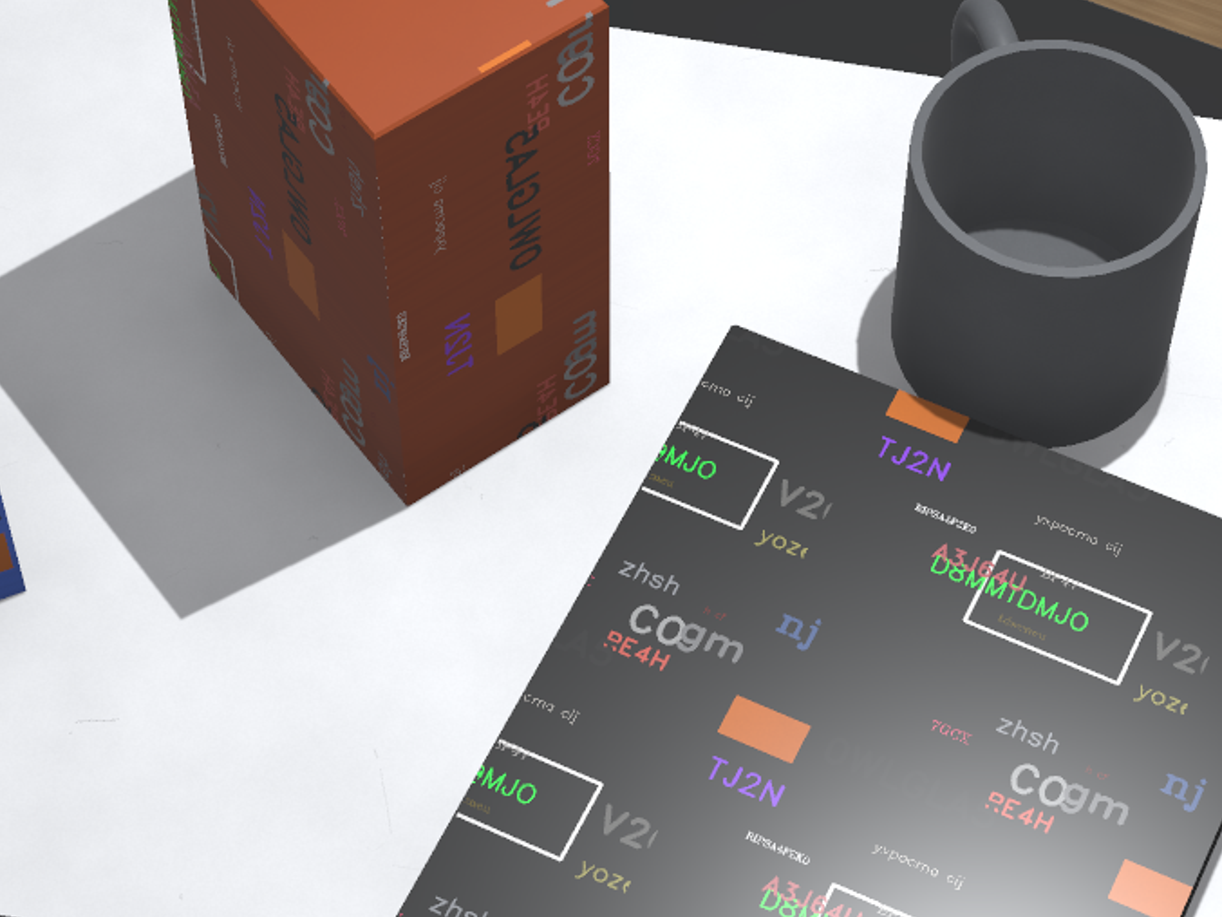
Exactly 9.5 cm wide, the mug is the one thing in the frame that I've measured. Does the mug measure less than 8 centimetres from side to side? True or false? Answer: False
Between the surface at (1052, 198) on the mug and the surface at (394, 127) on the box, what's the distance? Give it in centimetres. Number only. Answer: 30.8
